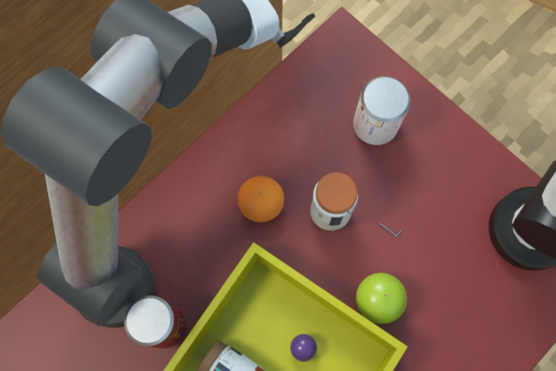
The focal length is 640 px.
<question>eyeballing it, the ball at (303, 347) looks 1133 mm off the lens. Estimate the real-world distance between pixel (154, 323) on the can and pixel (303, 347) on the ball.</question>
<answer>217 mm.</answer>
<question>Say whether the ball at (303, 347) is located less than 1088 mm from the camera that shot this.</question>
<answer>Yes.</answer>
